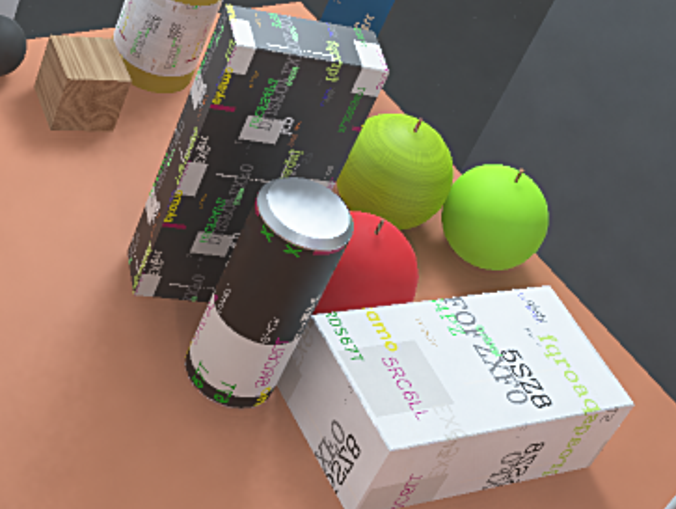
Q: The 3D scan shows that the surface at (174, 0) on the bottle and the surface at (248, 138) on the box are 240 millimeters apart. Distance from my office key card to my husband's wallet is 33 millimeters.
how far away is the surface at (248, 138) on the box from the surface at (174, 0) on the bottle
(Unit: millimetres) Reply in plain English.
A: 240 millimeters, as you mentioned.
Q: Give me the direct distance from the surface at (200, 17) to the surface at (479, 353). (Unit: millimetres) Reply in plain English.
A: I get 356 millimeters.
